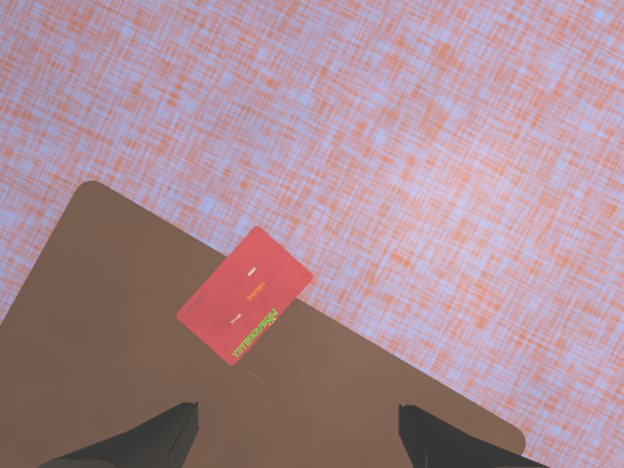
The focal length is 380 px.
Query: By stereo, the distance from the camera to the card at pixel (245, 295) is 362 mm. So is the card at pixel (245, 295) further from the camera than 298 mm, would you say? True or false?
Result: true
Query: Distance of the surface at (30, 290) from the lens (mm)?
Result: 353 mm
